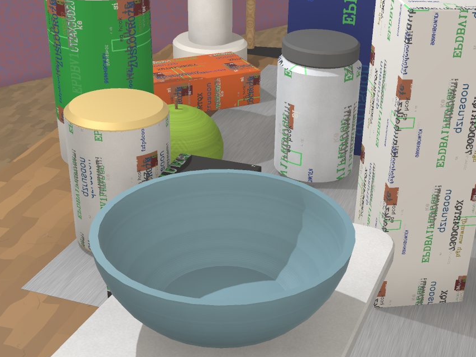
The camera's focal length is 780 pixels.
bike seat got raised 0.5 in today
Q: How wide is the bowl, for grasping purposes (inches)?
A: 3.3 in.
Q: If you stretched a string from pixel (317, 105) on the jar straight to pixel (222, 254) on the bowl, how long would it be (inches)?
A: 14.7 in.
